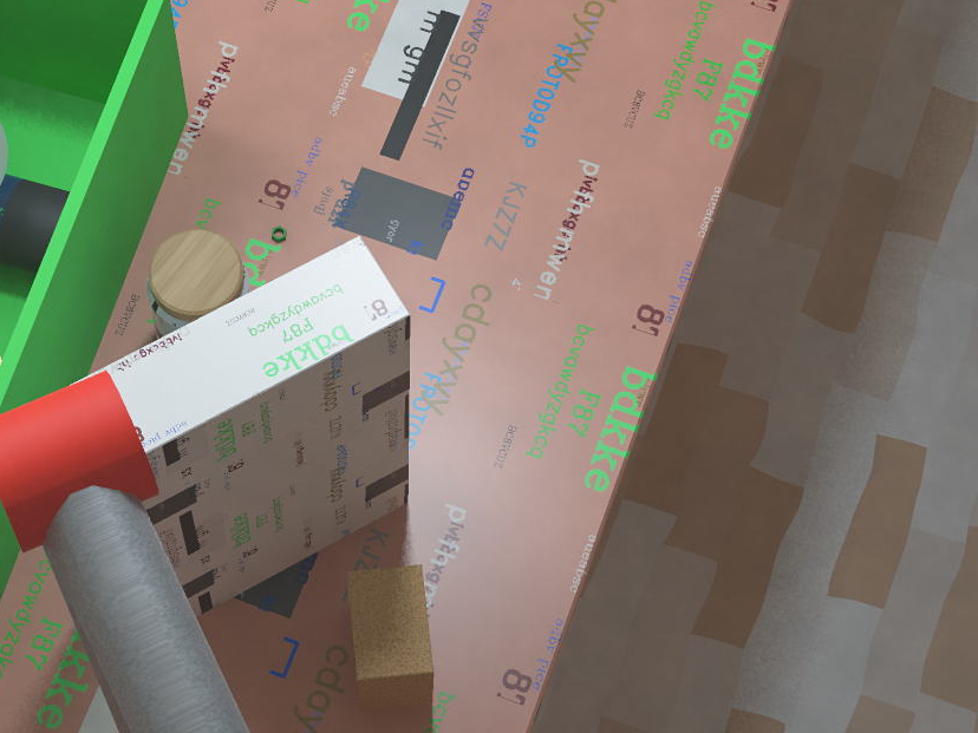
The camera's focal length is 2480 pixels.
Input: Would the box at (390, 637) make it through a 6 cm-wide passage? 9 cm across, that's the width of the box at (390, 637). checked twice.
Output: no
